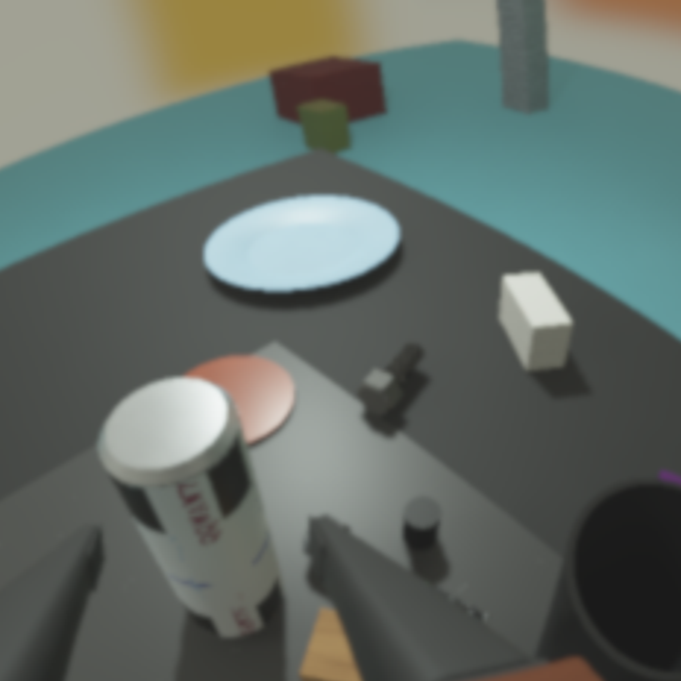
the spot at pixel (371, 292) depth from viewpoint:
492 mm.
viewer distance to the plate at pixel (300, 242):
569 mm.
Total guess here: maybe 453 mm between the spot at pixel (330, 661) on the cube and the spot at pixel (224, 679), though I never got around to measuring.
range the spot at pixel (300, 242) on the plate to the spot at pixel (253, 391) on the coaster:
223 mm.
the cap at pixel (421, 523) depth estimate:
277 mm.
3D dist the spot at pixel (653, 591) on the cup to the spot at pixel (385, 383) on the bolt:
204 mm.
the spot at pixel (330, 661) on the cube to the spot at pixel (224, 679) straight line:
63 mm.
